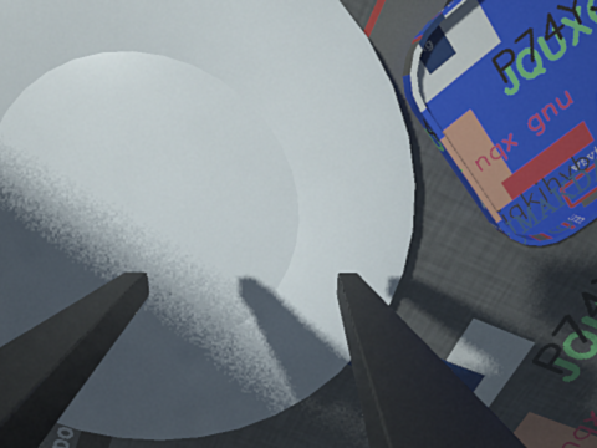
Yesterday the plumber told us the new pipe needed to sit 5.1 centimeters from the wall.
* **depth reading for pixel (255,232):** 18.3 centimeters
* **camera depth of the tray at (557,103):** 17 centimeters
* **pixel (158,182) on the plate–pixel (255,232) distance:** 5.2 centimeters
